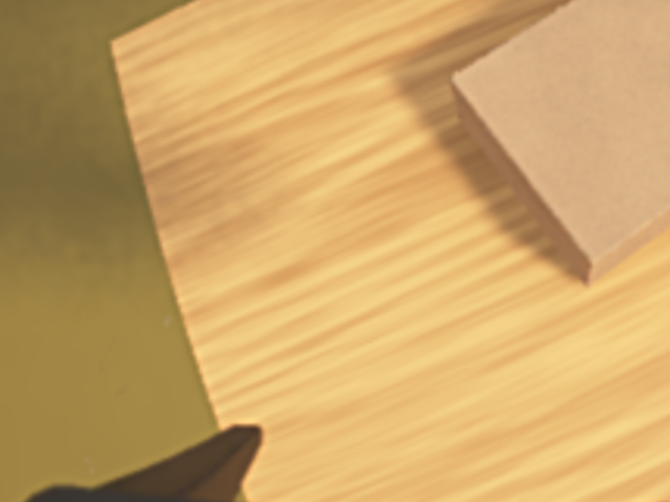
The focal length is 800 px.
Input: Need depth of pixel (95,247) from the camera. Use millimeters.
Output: 385
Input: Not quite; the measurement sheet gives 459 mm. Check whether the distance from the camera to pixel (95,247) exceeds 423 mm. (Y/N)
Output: Y
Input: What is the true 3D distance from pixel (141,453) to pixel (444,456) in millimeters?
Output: 163
